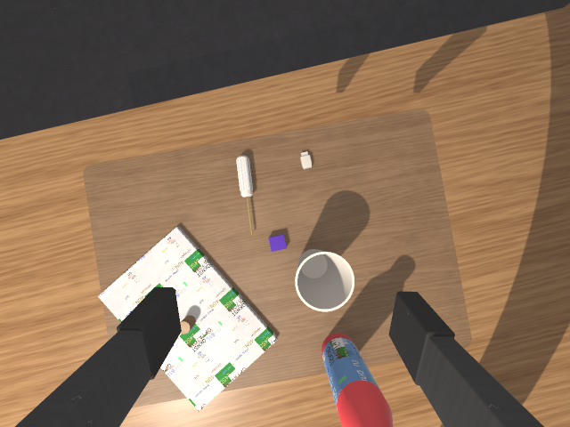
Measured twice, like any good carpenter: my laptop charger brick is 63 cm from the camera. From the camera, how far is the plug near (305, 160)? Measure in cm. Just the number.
36.2

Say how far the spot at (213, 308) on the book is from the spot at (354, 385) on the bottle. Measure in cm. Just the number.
22.6

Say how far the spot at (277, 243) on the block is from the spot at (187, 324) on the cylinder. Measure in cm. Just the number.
18.3

